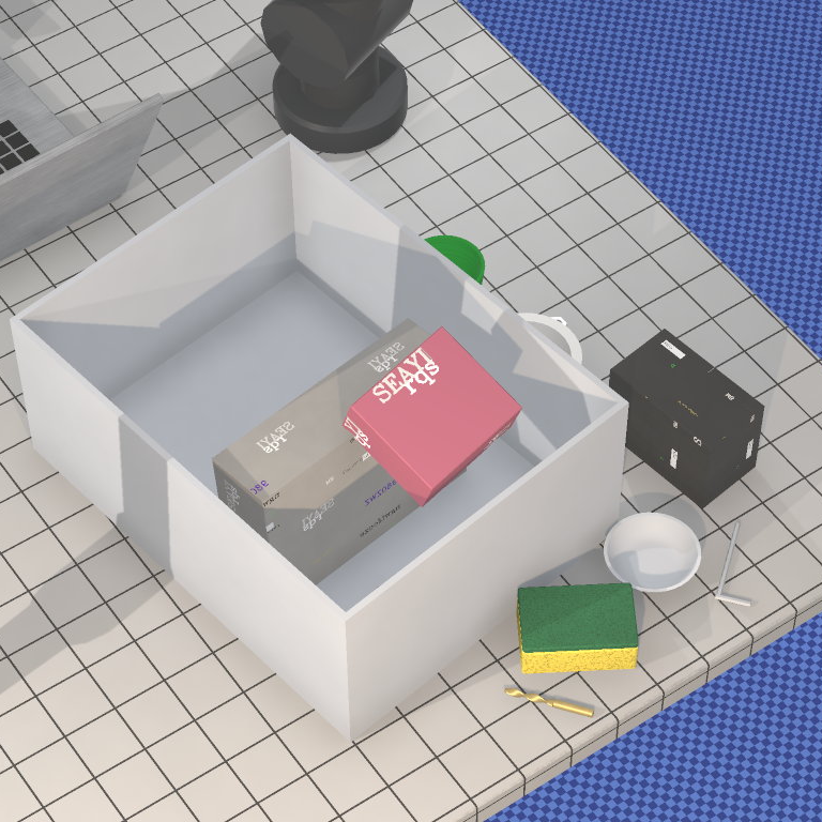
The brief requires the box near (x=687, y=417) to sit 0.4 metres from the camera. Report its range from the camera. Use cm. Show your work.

True span ≈ 14.5 cm
Edges: (617, 364), (749, 470)
Span in pixels = sqrt((749 - 617)^2 + (470 - 364)^2) = 169 px
Focal length ≈ 2770 px
Distance = focal length * true span / span in pixels = 2770 * 14.5 / 169 = 237.7 cm
